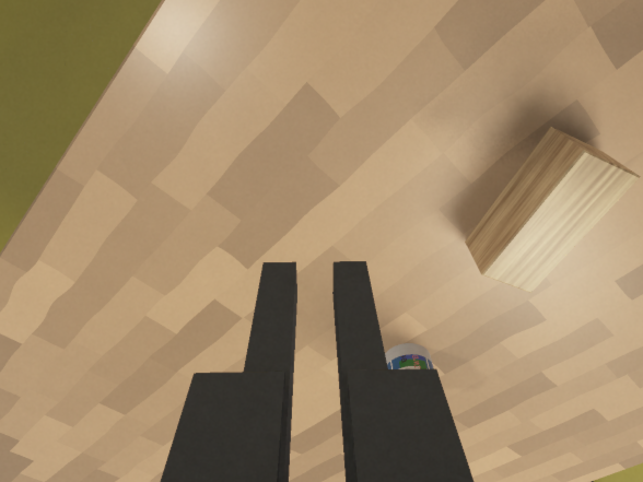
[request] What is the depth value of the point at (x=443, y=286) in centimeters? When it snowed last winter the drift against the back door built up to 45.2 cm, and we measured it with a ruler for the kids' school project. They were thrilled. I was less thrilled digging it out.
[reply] About 38.1 cm.
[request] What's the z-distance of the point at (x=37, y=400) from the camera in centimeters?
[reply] Maybe 48.5 cm.
